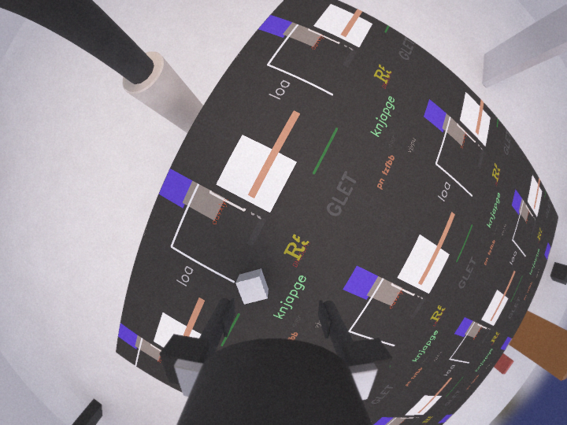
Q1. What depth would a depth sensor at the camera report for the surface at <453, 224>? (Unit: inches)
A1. 13.3 in

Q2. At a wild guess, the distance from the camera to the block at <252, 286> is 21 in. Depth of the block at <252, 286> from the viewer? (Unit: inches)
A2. 11.7 in

